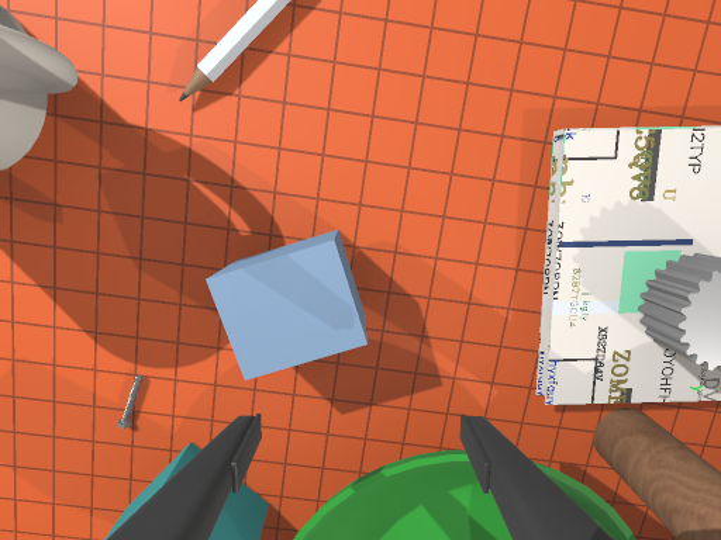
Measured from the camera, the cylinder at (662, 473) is 16 cm away.
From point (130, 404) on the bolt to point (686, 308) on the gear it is 23 cm.
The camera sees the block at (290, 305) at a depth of 15 cm.
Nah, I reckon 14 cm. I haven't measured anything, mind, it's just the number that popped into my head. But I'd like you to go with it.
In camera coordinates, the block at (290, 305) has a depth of 15 cm.
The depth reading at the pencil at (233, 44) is 16 cm.
